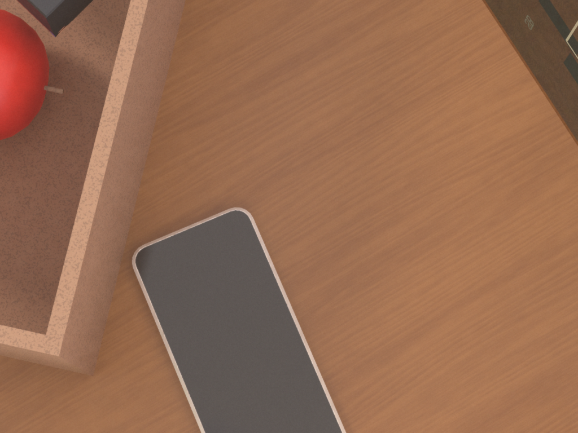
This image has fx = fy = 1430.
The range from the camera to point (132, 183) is 0.763 m.
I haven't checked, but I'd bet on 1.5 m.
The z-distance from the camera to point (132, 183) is 0.763 m.
